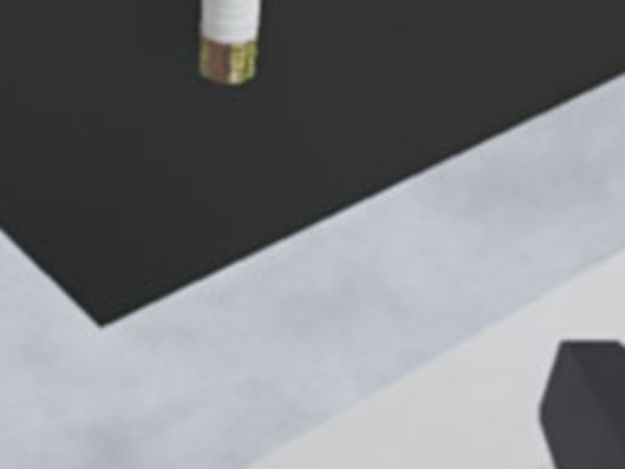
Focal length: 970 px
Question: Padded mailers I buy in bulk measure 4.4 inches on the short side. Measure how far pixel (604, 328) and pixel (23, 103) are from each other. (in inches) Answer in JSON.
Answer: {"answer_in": 44.3}

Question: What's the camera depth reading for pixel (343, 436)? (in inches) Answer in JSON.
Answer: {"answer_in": 59.3}

